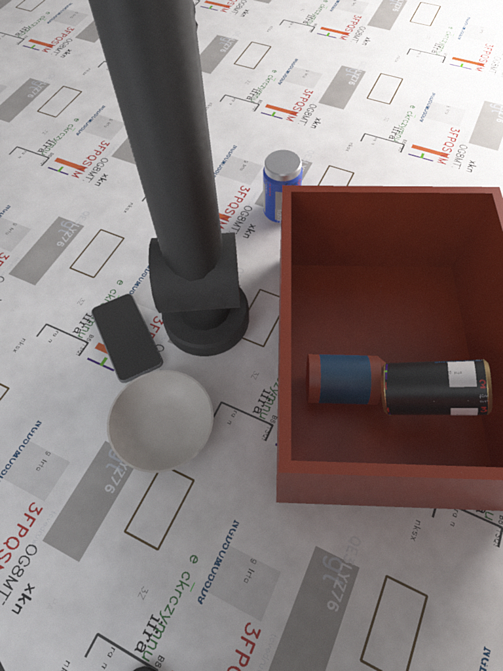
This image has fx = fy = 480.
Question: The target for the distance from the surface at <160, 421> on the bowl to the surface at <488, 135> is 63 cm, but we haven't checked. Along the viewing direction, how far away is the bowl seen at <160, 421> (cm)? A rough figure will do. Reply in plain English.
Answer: The camera sees the bowl seen at <160, 421> at a depth of 68 cm.

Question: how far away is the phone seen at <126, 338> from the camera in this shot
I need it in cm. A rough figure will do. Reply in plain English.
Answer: Measured from the camera, the phone seen at <126, 338> is 75 cm away.

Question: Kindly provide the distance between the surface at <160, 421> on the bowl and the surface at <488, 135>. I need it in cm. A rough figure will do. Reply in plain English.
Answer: The segment joining the surface at <160, 421> on the bowl and the surface at <488, 135> has a length of 85 cm.

